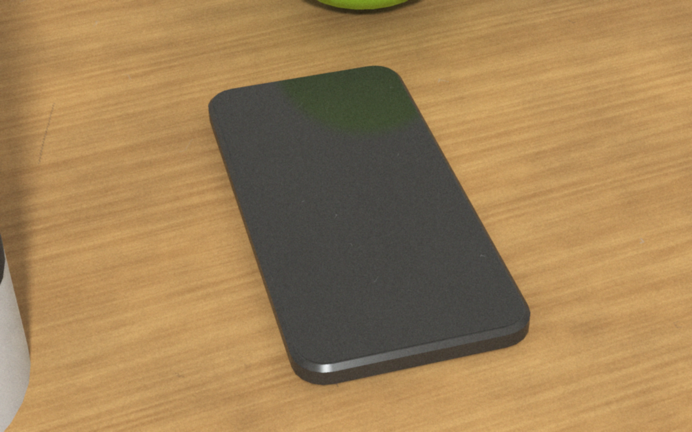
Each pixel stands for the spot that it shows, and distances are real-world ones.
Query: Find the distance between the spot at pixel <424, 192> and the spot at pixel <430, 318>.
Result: 2.3 inches.
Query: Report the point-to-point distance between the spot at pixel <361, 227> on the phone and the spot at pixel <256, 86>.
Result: 3.5 inches.
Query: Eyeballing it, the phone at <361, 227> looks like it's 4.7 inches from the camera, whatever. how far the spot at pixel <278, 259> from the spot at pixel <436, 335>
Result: 2.3 inches.
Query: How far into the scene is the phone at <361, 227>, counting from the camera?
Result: 16.3 inches.
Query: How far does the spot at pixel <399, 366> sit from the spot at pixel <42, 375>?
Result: 4 inches.
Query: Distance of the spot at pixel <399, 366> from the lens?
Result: 14.7 inches.
